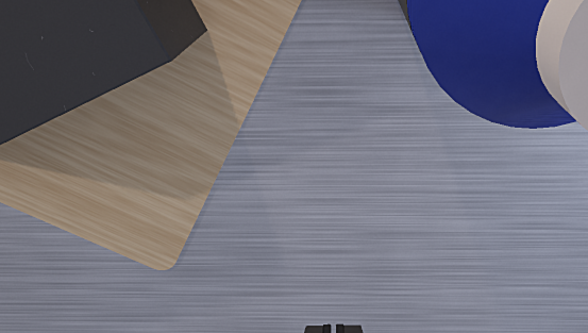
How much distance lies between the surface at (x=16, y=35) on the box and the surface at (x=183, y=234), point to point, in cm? 13.6
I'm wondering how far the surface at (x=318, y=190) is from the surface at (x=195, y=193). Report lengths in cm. 6.4
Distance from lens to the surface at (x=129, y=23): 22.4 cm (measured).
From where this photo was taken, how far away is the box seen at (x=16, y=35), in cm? 23
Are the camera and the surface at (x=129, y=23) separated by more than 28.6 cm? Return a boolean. False
